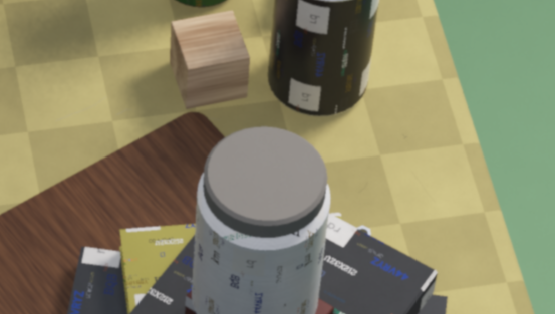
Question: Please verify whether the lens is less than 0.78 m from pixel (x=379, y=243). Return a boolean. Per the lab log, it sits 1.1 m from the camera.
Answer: False

